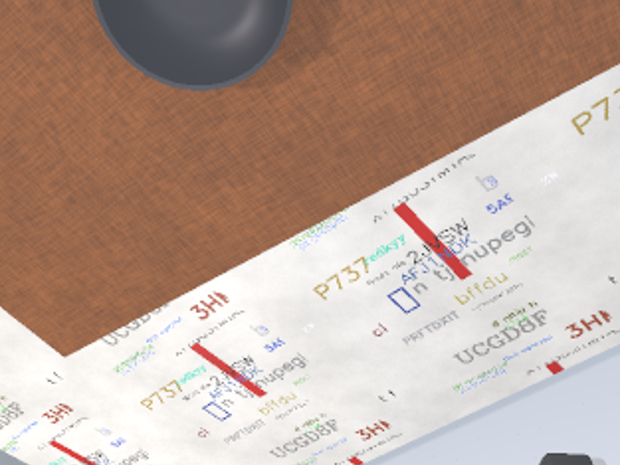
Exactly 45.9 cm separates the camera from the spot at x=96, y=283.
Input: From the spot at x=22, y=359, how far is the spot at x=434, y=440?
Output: about 43.1 cm
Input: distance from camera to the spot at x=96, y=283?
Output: 45.9 cm
